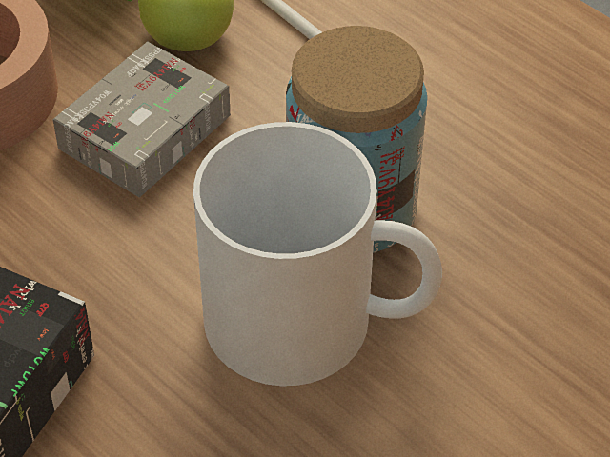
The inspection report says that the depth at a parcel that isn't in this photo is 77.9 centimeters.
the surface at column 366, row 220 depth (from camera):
70.4 centimeters
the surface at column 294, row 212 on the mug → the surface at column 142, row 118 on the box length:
12.3 centimeters
